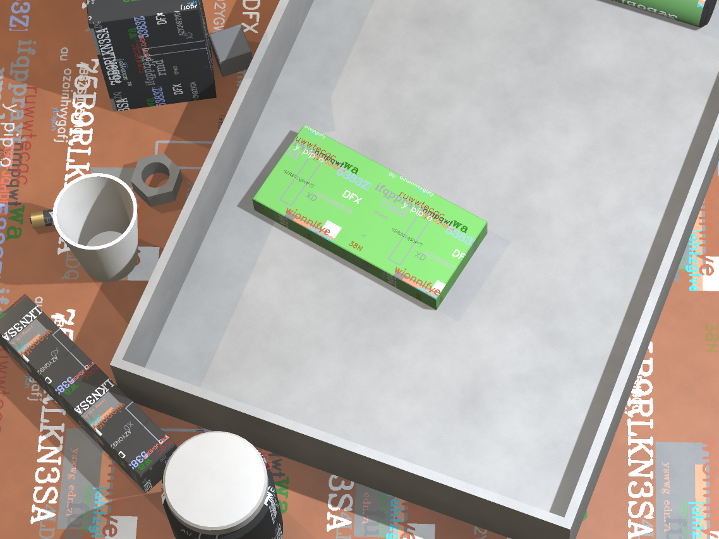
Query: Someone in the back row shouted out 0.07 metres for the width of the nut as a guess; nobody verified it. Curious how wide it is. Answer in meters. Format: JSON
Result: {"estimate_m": 0.04}
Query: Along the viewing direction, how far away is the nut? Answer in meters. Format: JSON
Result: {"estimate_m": 2.23}
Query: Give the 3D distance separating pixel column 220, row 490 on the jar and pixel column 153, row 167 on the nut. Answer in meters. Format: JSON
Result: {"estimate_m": 0.37}
